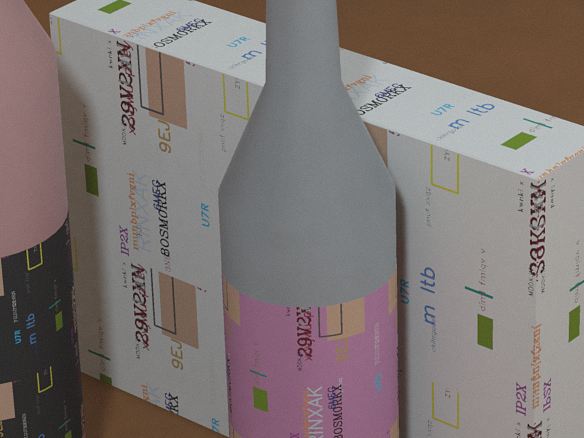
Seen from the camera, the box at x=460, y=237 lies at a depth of 1192 mm.
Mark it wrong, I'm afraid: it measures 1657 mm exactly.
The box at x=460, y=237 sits 1657 mm from the camera.
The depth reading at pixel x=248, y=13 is 2502 mm.
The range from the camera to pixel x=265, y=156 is 1594 mm.
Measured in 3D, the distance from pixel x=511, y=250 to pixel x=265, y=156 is 160 mm.
